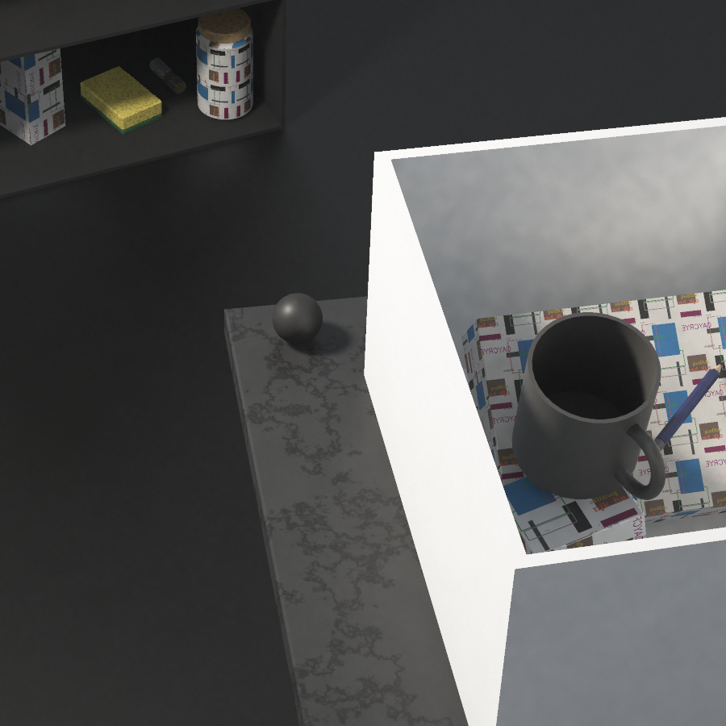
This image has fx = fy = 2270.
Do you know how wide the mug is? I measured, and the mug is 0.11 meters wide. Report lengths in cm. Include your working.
Physical span ≈ 11.0 cm (given)
So the width is 11.0 cm.
